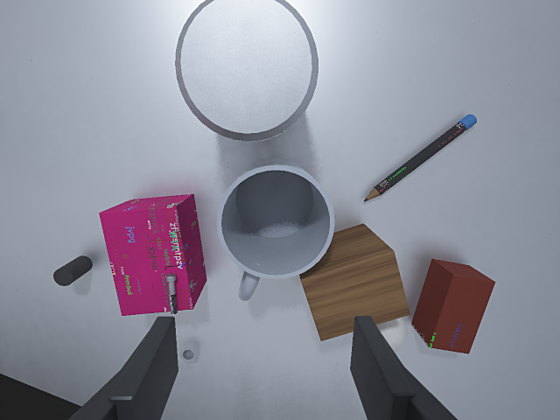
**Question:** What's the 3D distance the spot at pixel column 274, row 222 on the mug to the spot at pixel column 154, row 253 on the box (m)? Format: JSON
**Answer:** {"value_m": 0.105}

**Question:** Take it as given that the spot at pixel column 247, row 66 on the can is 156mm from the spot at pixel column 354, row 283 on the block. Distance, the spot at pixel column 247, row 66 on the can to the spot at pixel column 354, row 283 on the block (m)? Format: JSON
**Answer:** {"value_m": 0.156}

